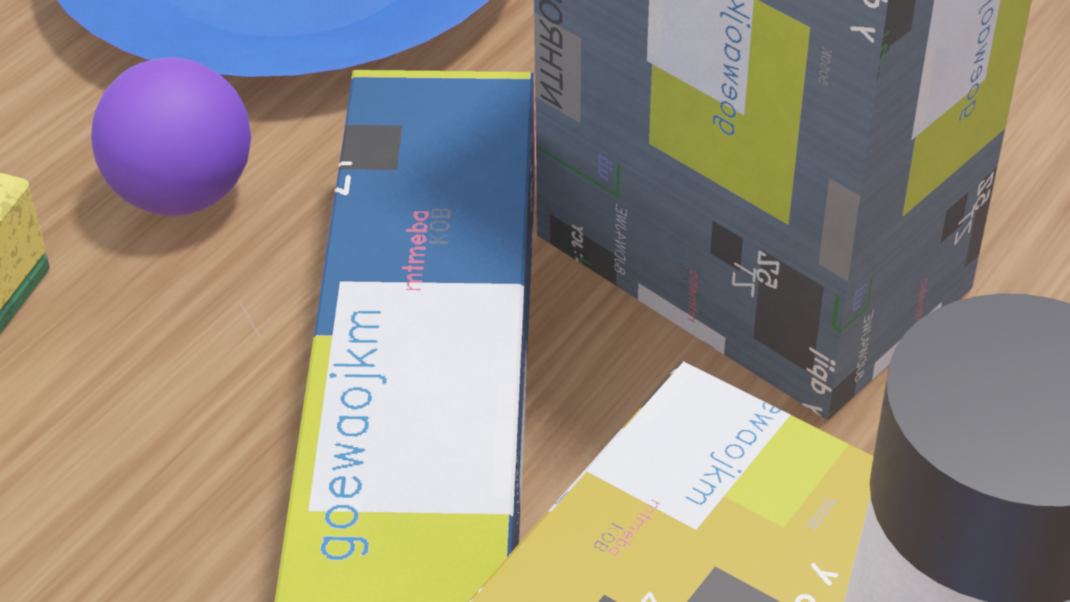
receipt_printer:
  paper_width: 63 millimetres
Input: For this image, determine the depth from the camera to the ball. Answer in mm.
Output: 539 millimetres
